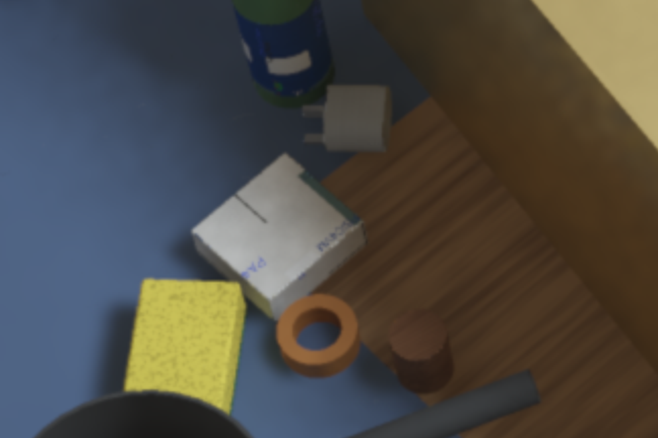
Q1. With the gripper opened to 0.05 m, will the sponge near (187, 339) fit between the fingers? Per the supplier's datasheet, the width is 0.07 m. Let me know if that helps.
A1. no

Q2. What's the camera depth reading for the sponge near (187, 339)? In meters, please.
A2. Seen from the camera, the sponge near (187, 339) lies at a depth of 2.29 m.

